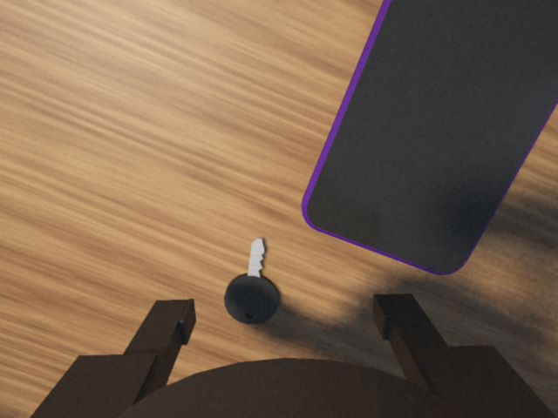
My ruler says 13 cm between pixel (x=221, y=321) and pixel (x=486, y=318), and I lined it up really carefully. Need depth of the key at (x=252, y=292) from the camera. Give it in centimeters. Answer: 16.7 cm
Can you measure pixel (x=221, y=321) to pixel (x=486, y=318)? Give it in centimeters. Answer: 13 cm
